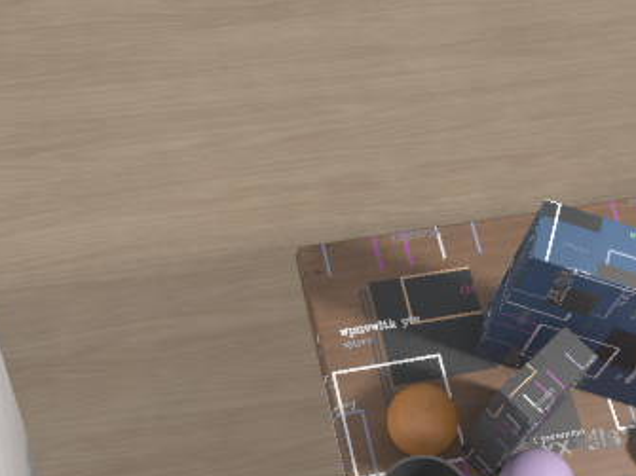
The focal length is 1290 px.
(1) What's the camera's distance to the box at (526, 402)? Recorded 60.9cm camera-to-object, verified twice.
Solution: 60.9cm.
